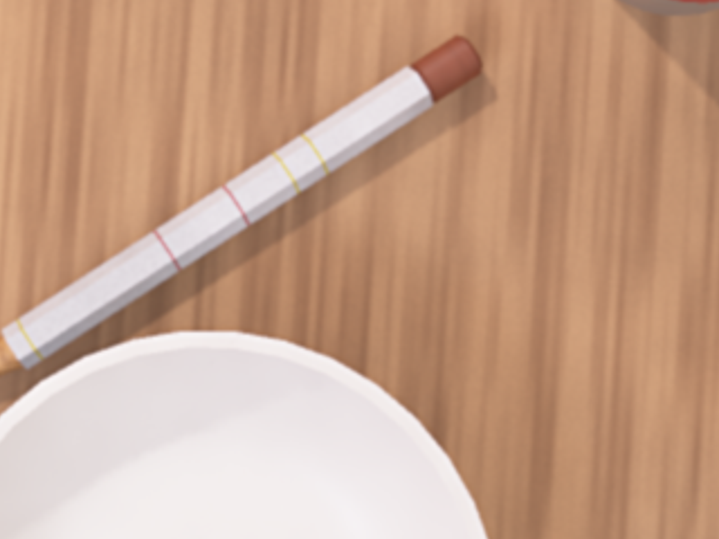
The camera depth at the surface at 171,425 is 34.7cm.
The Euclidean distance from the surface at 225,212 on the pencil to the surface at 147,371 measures 3.8cm.
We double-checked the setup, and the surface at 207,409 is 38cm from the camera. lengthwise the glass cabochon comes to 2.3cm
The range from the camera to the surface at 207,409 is 38cm.
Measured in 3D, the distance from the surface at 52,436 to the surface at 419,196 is 10.2cm.
